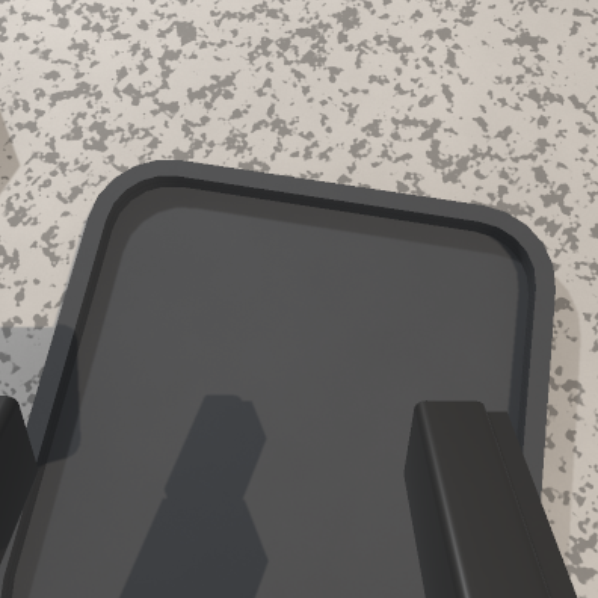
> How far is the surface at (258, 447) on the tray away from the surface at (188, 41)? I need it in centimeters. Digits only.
15
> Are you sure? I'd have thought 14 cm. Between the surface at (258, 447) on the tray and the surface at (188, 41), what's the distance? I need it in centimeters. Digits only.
15
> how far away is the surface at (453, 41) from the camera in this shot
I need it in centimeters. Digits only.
25
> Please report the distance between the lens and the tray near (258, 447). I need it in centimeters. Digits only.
20
